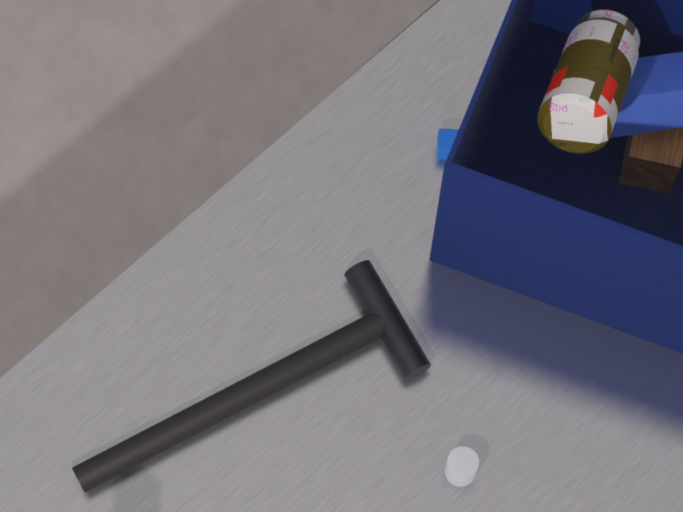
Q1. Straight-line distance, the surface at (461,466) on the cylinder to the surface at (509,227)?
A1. 0.21 meters

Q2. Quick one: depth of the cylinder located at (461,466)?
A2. 1.64 meters

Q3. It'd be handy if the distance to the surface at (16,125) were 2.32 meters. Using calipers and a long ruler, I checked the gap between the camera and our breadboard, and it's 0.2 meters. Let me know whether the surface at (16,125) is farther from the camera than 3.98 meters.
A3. No

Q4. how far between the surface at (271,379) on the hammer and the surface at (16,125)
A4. 0.96 meters

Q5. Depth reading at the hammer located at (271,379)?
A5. 1.67 meters

